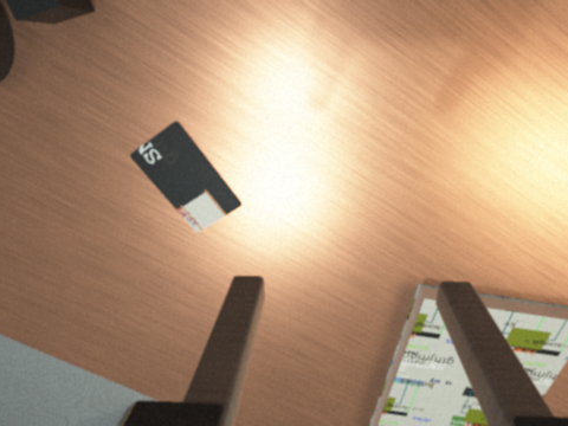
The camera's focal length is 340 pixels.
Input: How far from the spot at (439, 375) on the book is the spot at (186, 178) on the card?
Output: 31 centimeters.
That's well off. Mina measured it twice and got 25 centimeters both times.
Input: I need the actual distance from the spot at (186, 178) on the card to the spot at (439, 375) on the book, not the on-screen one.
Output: 25 centimeters.
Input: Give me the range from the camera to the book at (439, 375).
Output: 27 centimeters.
